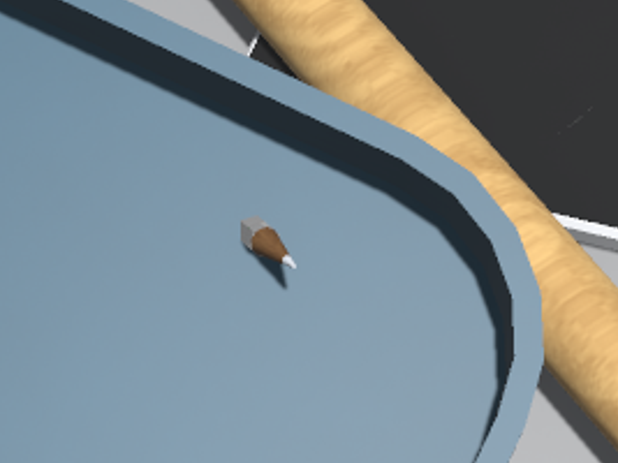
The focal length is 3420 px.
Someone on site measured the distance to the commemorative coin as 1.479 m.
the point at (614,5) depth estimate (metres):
0.845
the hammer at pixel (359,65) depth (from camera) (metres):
0.827
